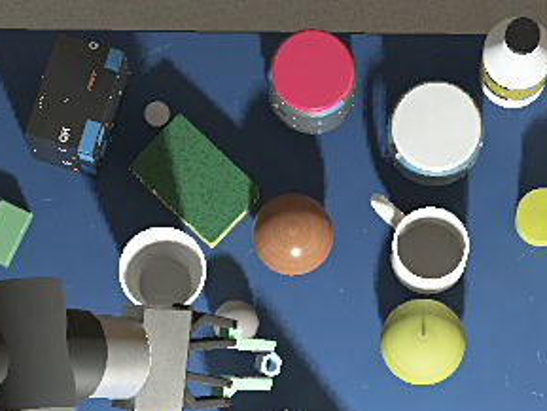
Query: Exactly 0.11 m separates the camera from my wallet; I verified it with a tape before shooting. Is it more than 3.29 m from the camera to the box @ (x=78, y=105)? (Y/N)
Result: Y.
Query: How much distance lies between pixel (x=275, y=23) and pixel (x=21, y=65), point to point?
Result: 0.84 m.
